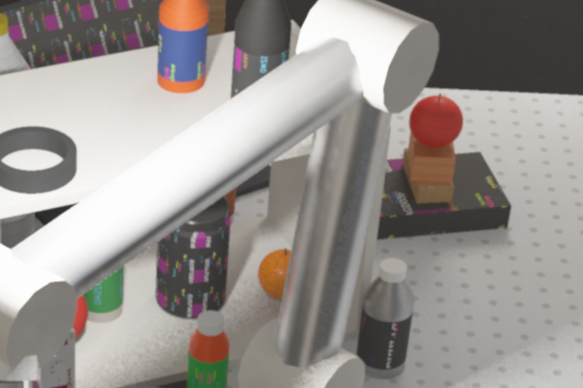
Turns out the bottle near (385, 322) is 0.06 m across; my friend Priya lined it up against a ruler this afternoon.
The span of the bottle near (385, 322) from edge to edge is 0.06 m.
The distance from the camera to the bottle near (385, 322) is 2.28 m.
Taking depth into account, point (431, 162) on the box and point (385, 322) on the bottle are 0.35 m apart.
